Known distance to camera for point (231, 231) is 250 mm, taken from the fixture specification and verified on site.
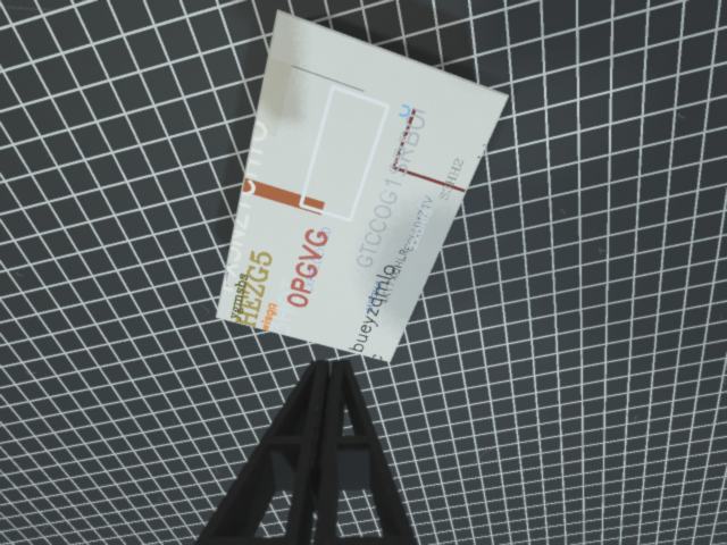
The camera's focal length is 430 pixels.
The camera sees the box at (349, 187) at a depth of 182 mm.
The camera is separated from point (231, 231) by 250 mm.
